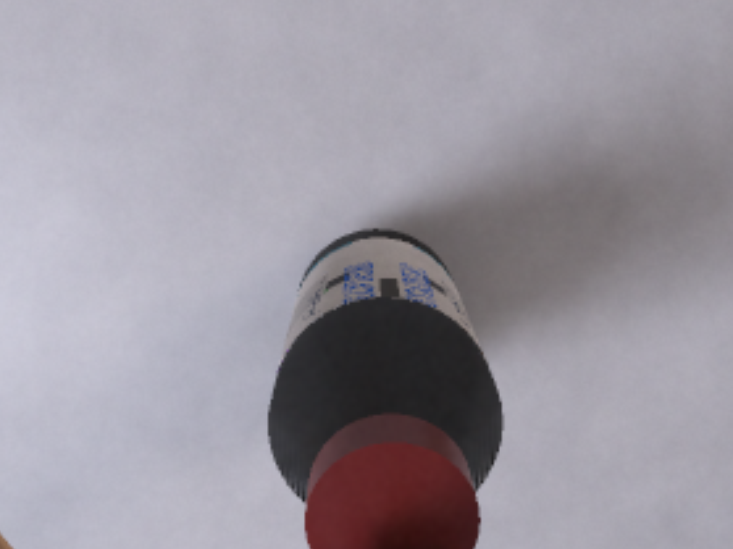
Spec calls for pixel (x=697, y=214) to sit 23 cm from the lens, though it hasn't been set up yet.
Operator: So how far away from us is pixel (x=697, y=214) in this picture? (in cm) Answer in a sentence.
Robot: It's about 29 centimeters away.
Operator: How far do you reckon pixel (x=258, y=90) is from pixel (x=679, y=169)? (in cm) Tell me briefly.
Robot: ~12.8 centimeters
